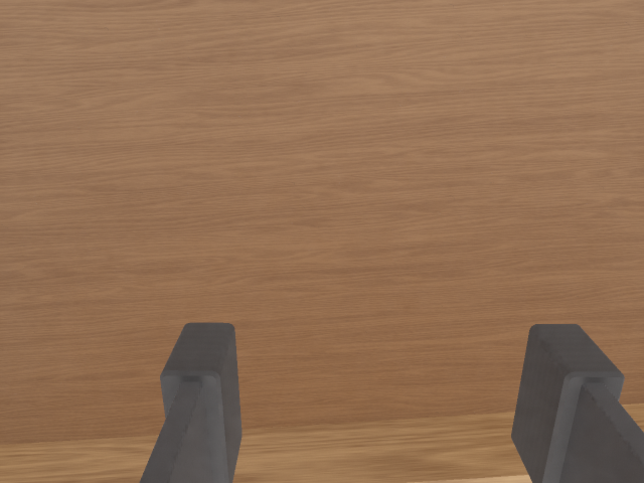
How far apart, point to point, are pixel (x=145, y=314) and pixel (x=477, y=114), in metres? roughly 0.722 m
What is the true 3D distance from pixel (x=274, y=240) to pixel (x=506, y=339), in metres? roughly 0.519 m
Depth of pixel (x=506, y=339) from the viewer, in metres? roughly 1.05 m
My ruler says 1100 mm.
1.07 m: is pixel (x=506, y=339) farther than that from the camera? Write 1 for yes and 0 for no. 1
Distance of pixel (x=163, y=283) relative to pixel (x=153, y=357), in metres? roughly 0.185 m
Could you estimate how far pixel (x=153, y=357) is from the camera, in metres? roughly 1.097 m
